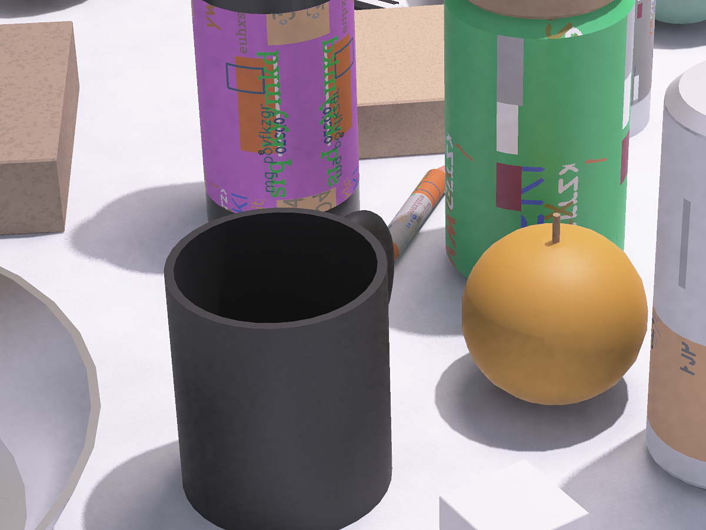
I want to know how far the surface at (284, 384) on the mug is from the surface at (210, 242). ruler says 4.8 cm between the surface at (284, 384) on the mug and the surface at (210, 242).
4.8 cm
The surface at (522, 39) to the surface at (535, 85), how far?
1.3 cm
